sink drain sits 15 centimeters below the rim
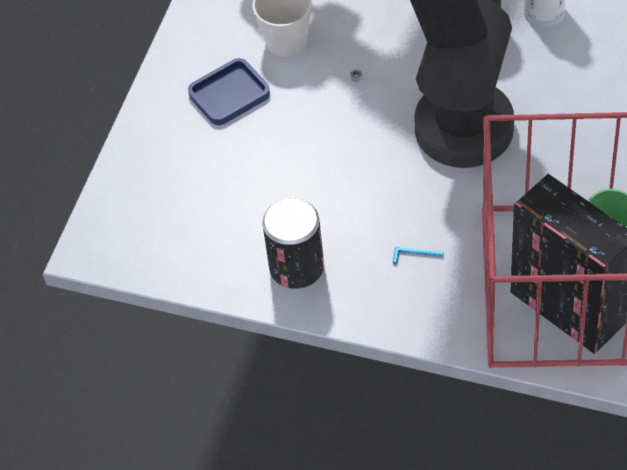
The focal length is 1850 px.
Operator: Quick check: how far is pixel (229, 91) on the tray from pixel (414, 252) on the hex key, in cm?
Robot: approximately 39 cm
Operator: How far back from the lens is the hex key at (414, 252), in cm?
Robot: approximately 247 cm
